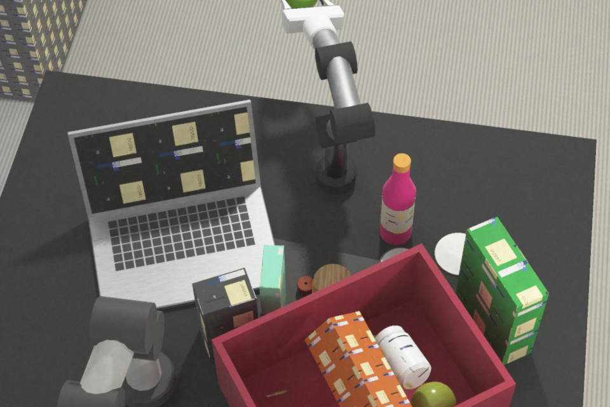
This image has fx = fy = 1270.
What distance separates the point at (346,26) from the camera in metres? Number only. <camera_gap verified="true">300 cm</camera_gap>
3
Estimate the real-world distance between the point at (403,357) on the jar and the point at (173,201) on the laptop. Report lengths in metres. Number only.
0.48
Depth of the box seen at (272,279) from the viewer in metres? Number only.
1.72
